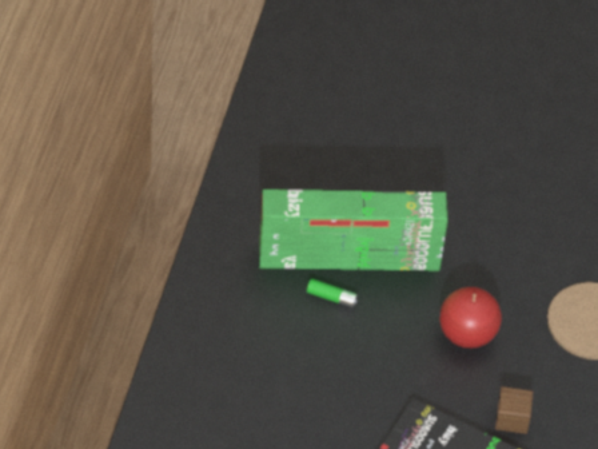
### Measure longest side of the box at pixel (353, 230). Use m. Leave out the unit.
0.19

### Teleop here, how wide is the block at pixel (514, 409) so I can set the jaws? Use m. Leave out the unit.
0.03

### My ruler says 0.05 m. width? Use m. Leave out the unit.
0.05

